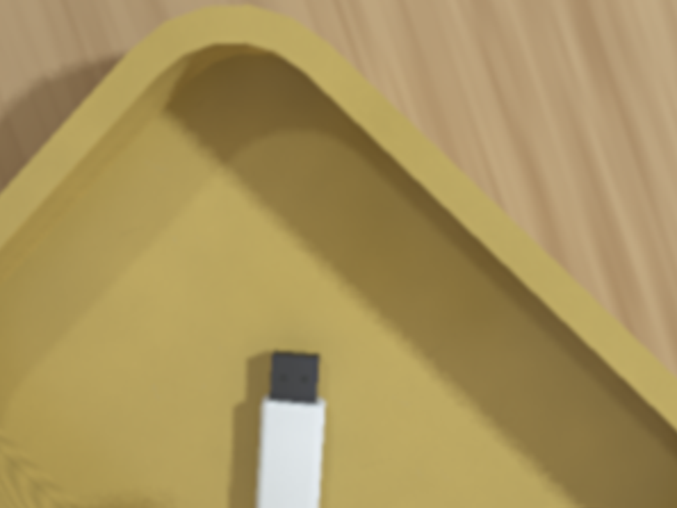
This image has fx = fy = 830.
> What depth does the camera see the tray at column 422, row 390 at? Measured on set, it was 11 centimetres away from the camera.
11 centimetres
